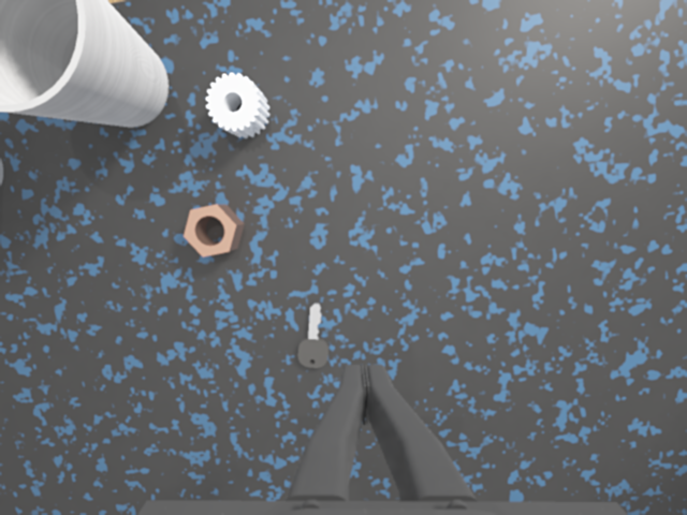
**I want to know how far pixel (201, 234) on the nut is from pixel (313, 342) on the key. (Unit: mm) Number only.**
111

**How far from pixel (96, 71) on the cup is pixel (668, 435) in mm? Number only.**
430

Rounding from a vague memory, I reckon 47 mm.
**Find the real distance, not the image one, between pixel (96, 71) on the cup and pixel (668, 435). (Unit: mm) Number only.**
430

